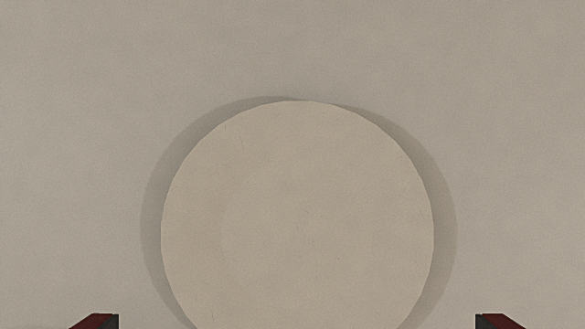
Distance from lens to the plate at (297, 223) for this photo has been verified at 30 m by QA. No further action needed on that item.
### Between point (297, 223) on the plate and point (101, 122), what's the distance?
Roughly 20cm.

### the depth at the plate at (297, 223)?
I think there's been a mix-up: it looks like 30cm, not 30 m.

